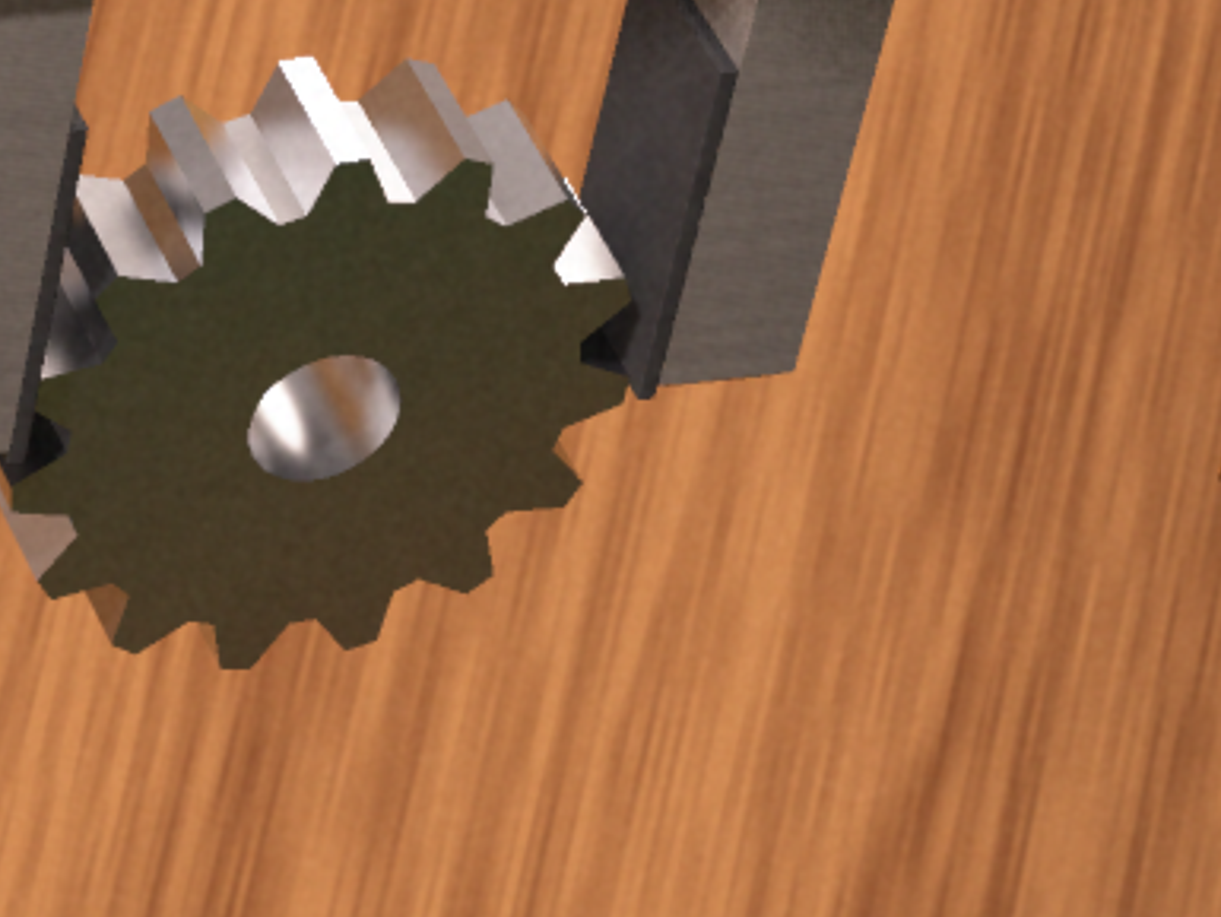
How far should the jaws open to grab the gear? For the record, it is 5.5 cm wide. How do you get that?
Actual span ~ 5.5 cm (as stated)
So the width is 5.5 cm.
